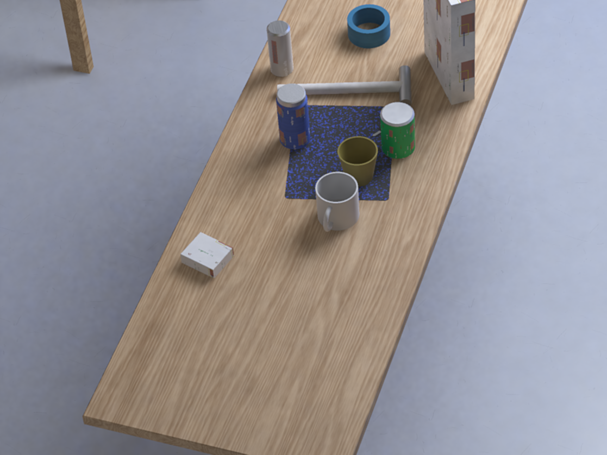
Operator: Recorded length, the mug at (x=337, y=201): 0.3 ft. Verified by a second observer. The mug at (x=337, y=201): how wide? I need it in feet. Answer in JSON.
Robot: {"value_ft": 0.2}
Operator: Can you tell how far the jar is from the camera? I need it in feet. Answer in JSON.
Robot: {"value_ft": 10.5}
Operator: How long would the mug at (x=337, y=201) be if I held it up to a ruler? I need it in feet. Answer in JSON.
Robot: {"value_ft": 0.3}
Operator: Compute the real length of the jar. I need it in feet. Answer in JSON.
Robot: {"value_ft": 0.4}
